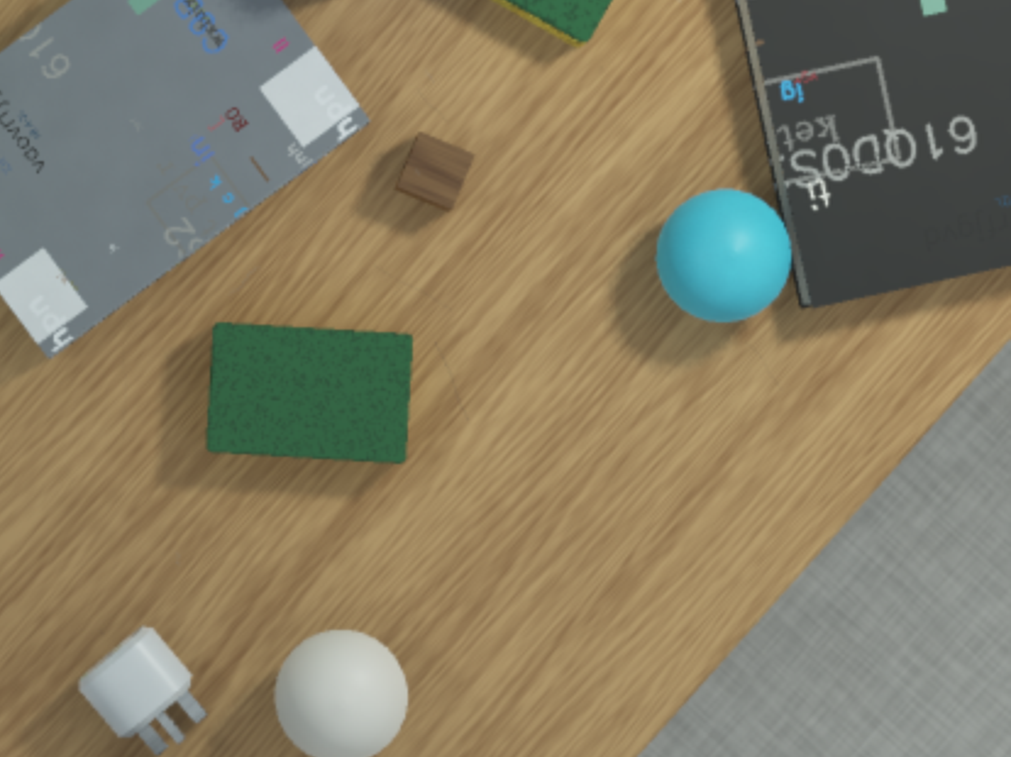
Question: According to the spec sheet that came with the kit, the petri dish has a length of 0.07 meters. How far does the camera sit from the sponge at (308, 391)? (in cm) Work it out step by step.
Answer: True span ≈ 8.4 cm
Endpoints: (211, 387), (409, 398)
Span in pixels = sqrt((409 - 211)^2 + (398 - 387)^2) = 198 px
Focal length ≈ 3160 px
Depth = focal length * true span / span in pixels = 3160 * 8.4 / 198 = 134.1 cm
